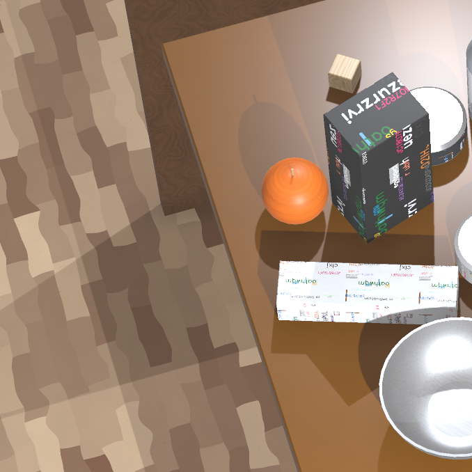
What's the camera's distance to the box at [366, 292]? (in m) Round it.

Maybe 3.7m.

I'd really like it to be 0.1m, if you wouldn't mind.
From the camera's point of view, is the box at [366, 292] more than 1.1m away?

Yes.

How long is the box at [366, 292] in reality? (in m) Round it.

Around 0.2m long.

